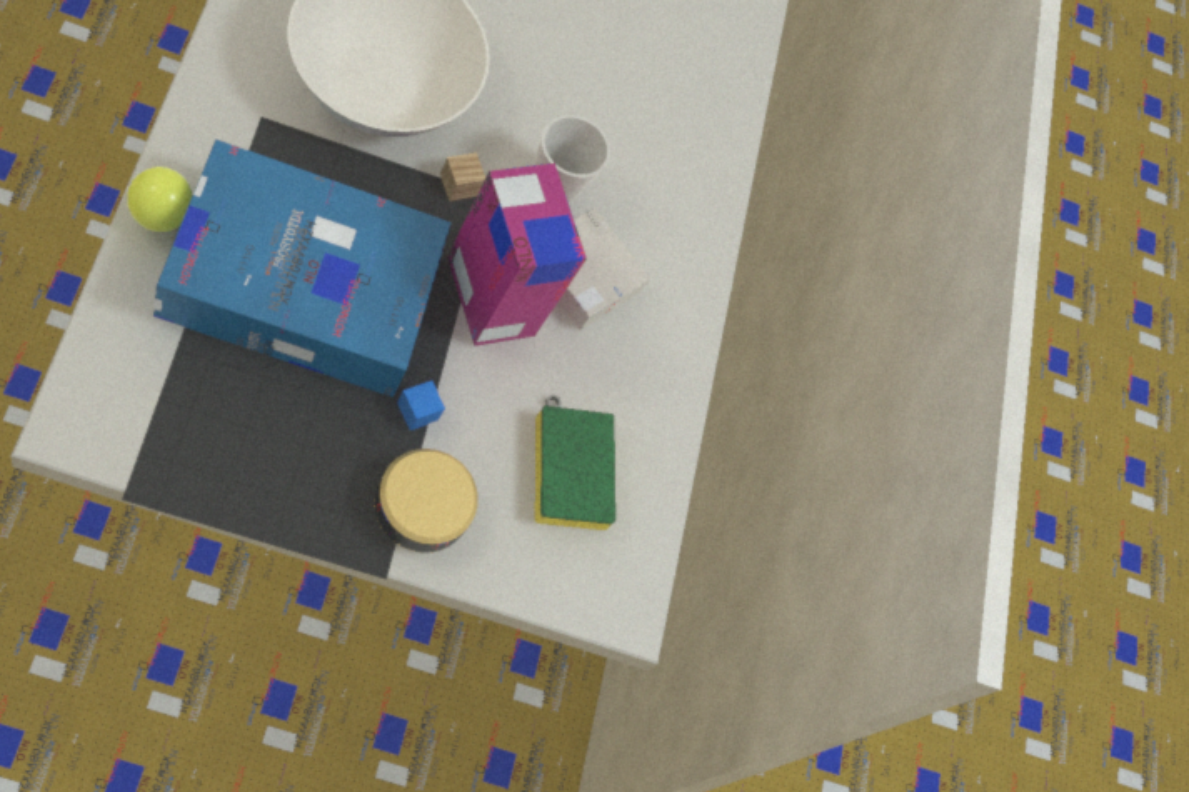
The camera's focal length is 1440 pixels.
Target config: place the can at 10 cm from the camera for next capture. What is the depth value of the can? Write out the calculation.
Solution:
Real size ~ 8.3 cm
Opposite edges: (382, 479), (470, 523)
Size in the image = sqrt((470 - 382)**2 + (523 - 479)**2) = 98 px
Distance = focal length * real size / size in the image = 1440 * 8.3 / 98 = 122.0 cm
